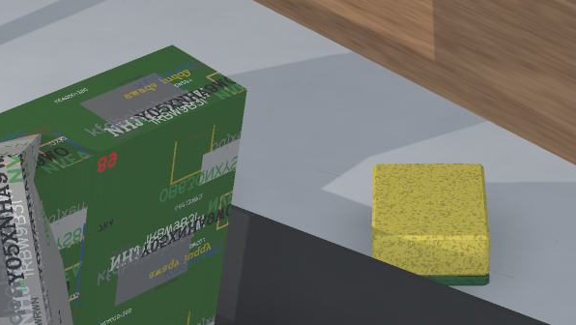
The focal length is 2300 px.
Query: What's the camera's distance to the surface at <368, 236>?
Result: It's roughly 143.4 centimeters from the lens.
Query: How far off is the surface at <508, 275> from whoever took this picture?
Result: Roughly 138.1 centimeters.
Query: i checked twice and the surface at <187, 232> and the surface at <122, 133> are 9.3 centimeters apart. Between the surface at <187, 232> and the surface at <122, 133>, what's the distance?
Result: You said it's 9.3 centimeters.
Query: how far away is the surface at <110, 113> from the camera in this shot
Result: The camera is 115.2 centimeters from the surface at <110, 113>.
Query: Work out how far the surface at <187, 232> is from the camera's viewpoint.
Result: 120.9 centimeters.
